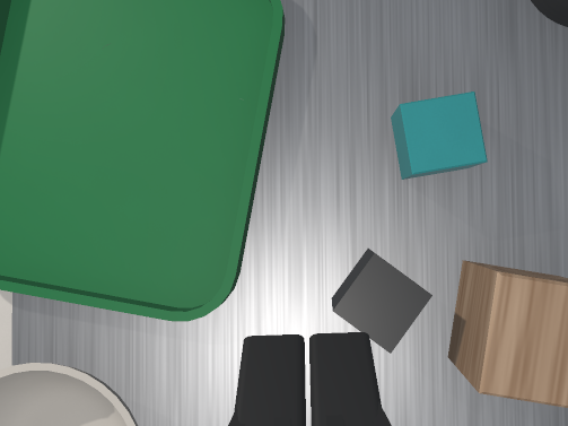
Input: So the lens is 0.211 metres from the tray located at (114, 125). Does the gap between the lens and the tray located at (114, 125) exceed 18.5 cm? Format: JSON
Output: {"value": true}
